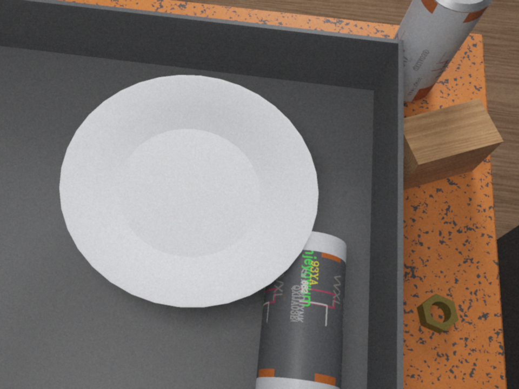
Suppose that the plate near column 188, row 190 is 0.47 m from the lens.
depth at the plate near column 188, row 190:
0.47 m
